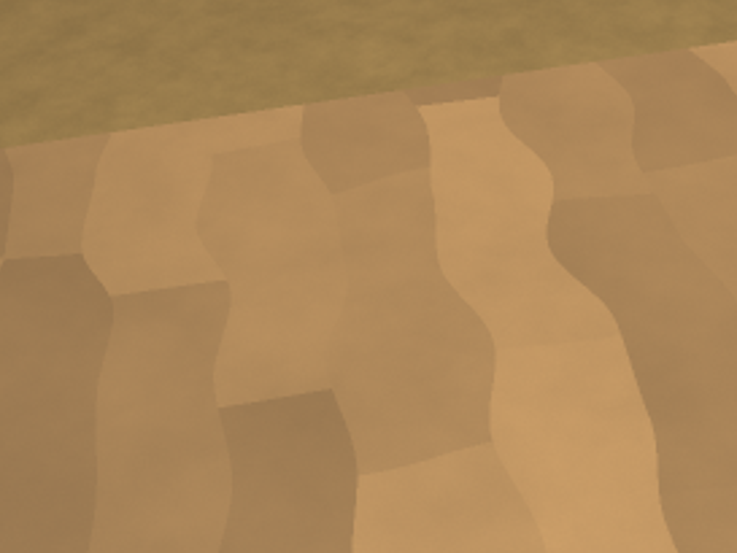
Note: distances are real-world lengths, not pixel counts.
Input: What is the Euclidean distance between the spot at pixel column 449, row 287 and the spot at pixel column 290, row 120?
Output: ~135 millimetres
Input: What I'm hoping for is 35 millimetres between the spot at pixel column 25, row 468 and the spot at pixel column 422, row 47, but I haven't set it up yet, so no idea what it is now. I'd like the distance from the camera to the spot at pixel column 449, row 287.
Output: Roughly 459 millimetres.
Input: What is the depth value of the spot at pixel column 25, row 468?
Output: Roughly 406 millimetres.
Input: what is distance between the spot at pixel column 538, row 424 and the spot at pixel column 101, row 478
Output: They're about 146 millimetres apart.
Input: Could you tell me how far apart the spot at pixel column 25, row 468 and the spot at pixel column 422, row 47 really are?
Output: Approximately 1450 millimetres.
